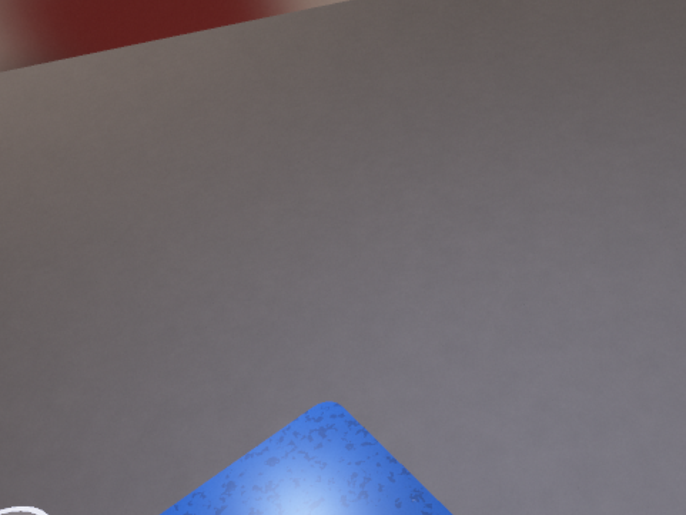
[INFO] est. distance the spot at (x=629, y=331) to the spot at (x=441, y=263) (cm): 60
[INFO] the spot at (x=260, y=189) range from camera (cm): 262
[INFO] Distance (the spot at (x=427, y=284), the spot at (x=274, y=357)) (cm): 50
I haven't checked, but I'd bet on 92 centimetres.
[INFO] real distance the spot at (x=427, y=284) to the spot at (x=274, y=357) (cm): 50
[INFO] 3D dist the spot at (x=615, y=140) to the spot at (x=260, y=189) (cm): 136
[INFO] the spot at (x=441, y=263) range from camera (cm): 200
